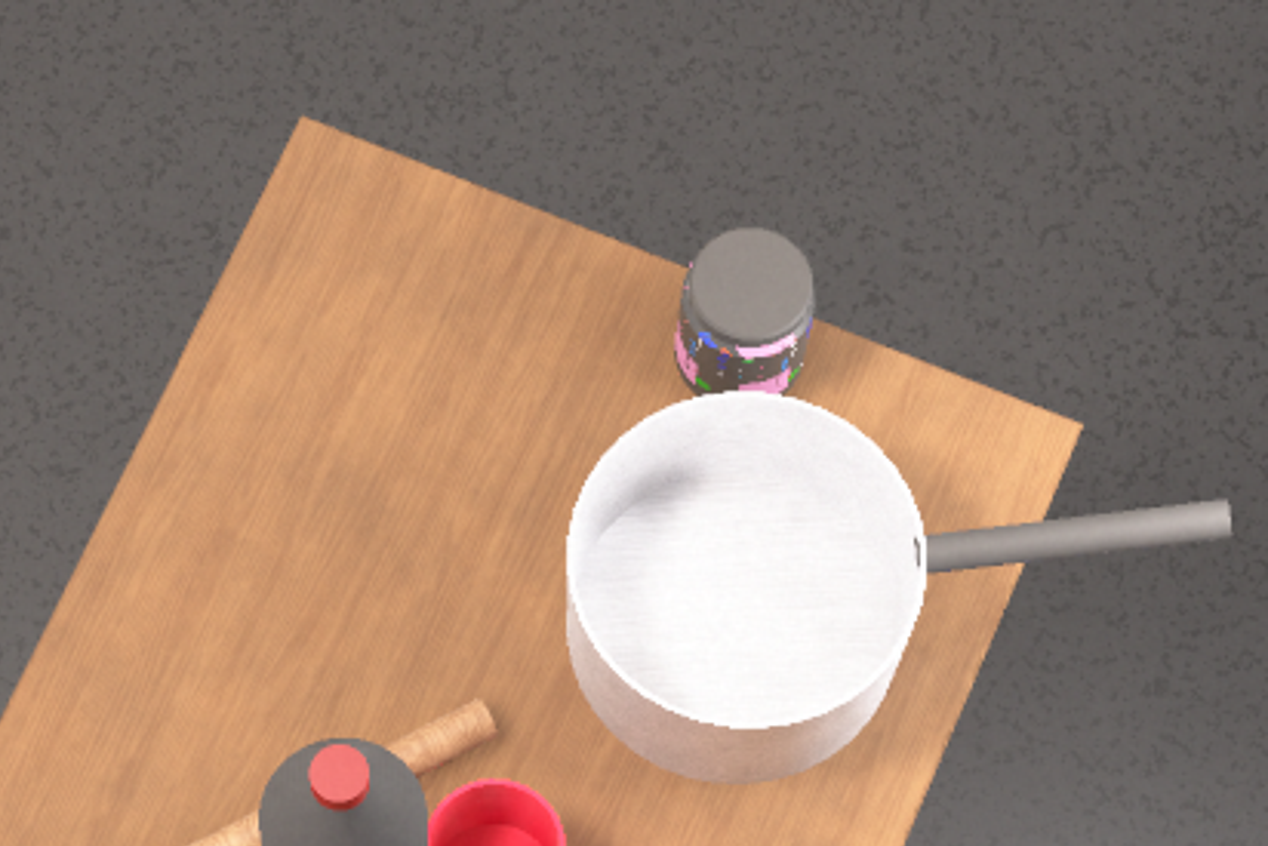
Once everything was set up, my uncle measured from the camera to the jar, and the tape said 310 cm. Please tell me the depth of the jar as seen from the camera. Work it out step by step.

Distance from the camera = 310.0 cm (as stated)
No estimate is needed, so the answer is 310.0 cm.
